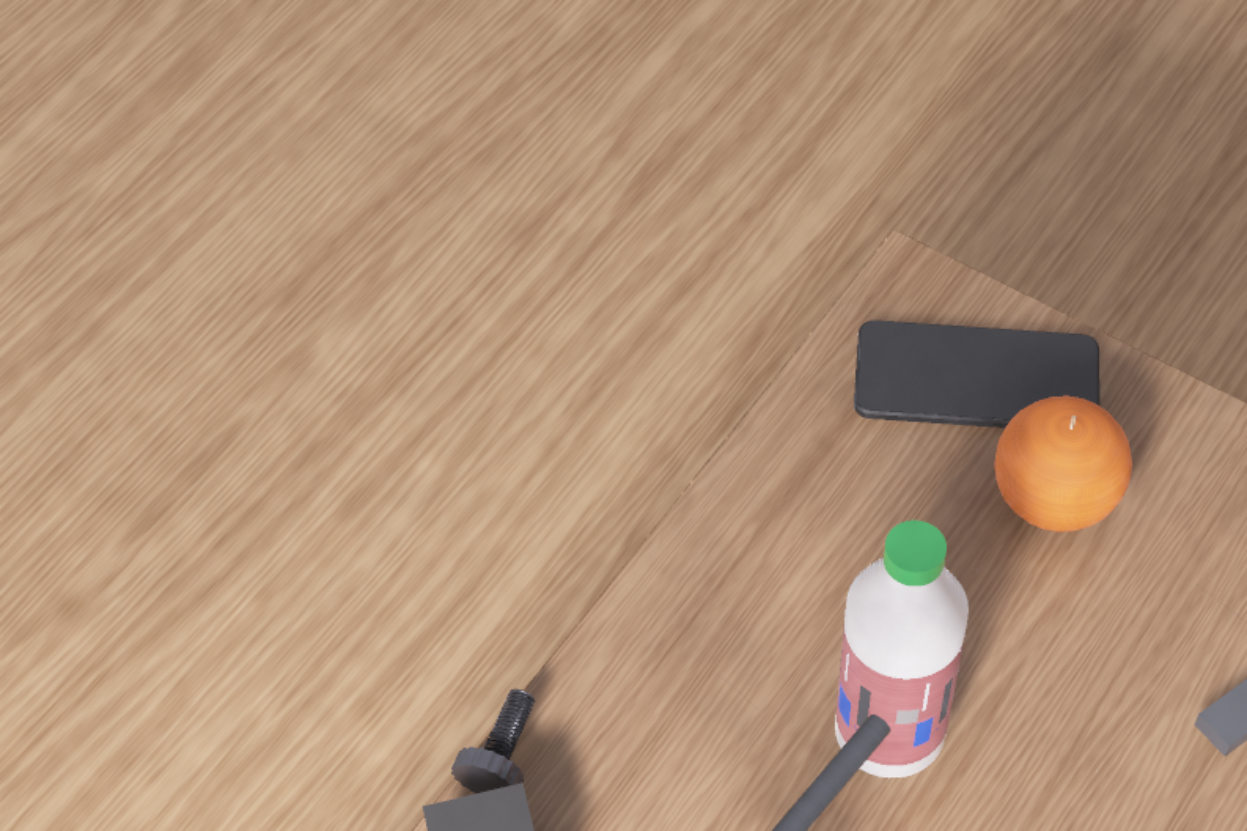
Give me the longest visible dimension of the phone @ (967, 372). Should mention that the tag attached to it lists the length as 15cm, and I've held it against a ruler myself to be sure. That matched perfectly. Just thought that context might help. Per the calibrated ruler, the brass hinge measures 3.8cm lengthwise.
15cm

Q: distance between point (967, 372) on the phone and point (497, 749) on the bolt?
38.3cm

